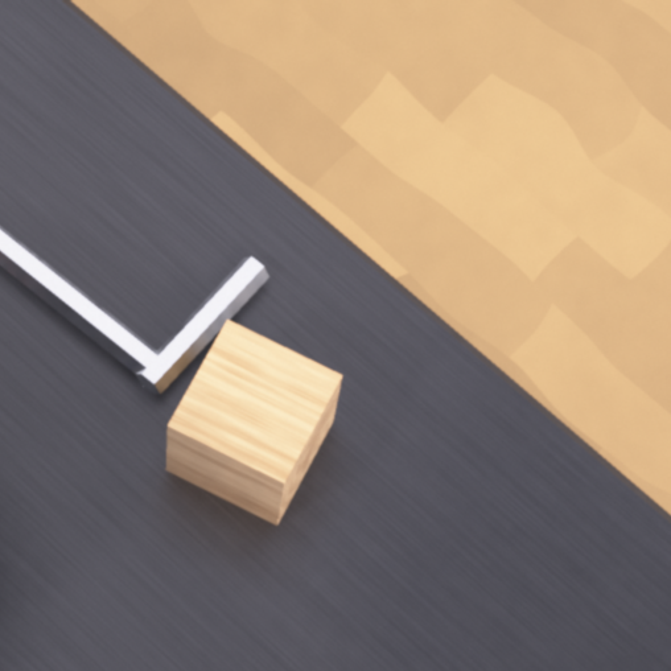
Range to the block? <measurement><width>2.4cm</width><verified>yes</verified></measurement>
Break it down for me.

Actual size ~ 2.4 cm, as given
Opposite edges: (188, 389), (315, 453)
Size in the image = sqrt((315 - 188)**2 + (453 - 389)**2) = 142 px
Focal length ~ 2480 px
Depth = focal length * actual size / size in the image = 2480 * 2.4 / 142 = 41.9 cm
